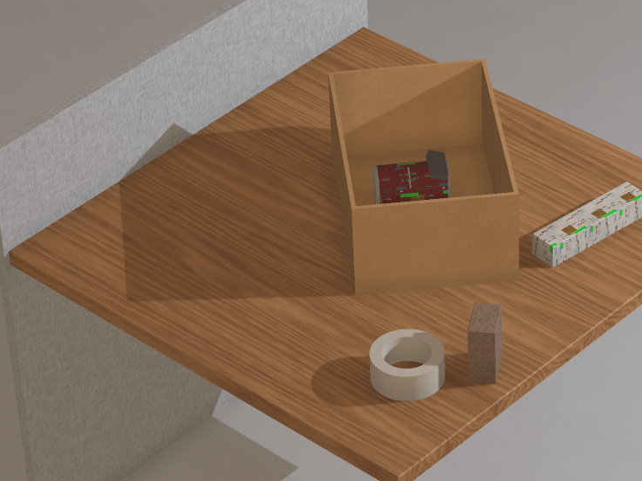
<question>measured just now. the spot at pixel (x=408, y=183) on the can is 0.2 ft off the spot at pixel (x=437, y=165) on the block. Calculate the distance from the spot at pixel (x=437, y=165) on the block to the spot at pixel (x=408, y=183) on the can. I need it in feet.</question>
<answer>0.2 ft.</answer>
